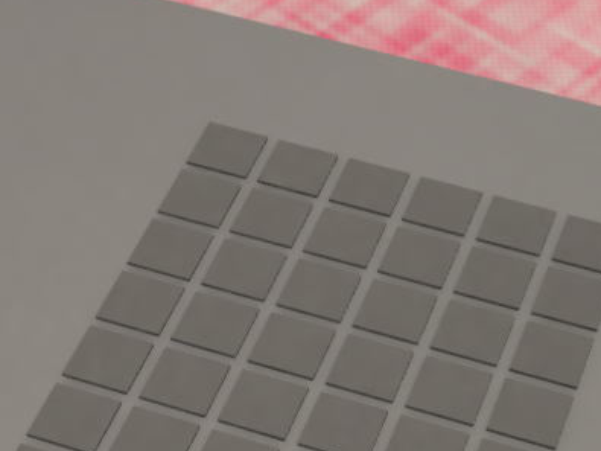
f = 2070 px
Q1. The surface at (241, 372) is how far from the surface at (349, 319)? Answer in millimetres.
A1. The direct distance between the surface at (349, 319) and the surface at (241, 372) works out to 31 millimeters.

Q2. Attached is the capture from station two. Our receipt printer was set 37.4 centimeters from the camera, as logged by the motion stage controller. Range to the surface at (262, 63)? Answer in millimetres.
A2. Along the camera's viewing axis, the surface at (262, 63) is 551 millimeters out.

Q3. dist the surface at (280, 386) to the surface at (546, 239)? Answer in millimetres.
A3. The vector from the surface at (280, 386) to the surface at (546, 239) has a length of 81 millimeters.

